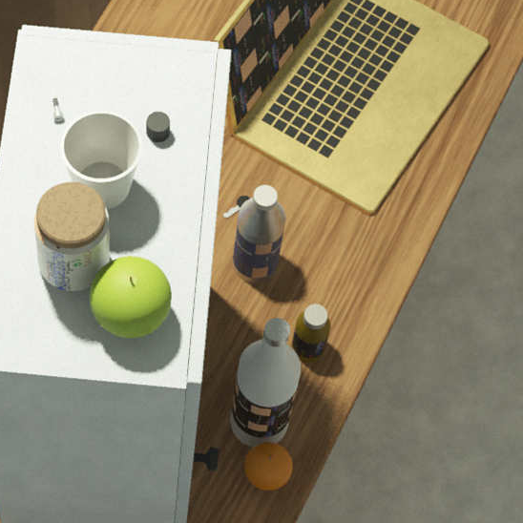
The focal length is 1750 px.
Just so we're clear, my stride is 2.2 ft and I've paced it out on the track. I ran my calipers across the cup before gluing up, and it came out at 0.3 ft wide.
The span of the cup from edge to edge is 0.3 ft.
